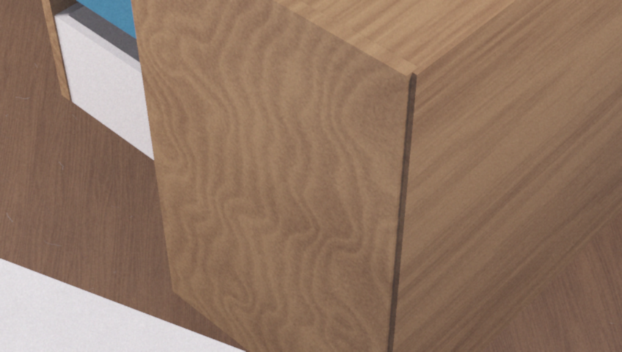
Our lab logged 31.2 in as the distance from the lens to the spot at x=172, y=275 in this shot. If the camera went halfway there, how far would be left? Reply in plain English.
Going by the figure you gave, it's 15.6 in.
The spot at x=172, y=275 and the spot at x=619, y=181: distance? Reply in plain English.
I get 13.1 in.
